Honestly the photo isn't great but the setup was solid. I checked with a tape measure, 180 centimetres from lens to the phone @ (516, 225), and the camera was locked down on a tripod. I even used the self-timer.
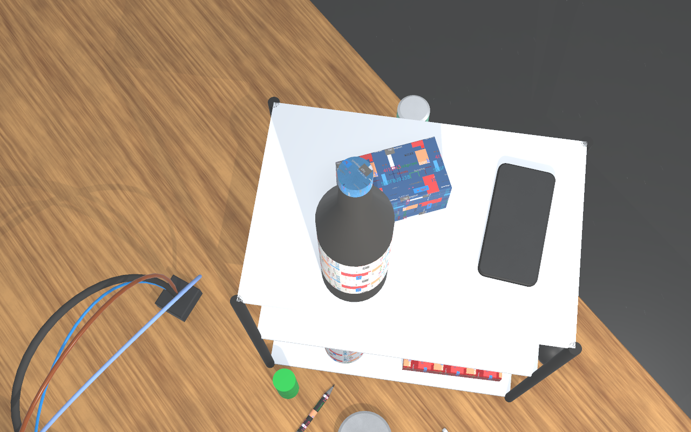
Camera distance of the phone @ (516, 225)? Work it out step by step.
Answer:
Distance ≈ 180.0 cm, as given
Answer: 180.0 cm
